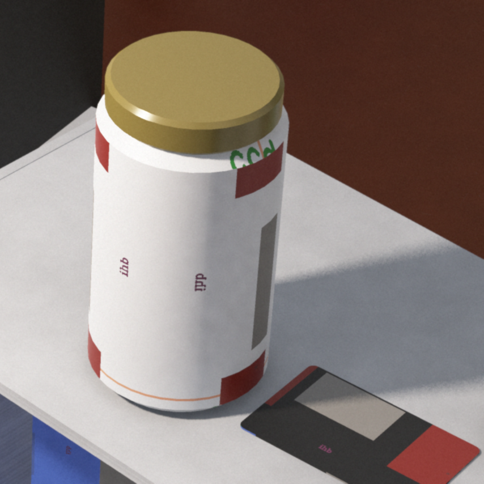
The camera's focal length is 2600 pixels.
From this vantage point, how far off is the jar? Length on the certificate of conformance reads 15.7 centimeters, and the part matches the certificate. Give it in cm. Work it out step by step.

Actual span = 15.7 cm (your figure)
Endpoints: (167, 410), (200, 32)
Apparent span = √((200 - 167)² + (410 - 32)²) = 379 px
Distance = focal length · actual span / apparent span = 2600 · 15.7 / 379 = 107.7 cm
